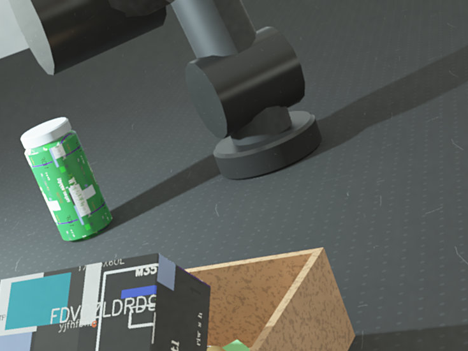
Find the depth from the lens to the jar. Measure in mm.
around 1190 mm

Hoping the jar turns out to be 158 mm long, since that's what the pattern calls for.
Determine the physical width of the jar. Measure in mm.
around 64 mm

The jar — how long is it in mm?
around 148 mm

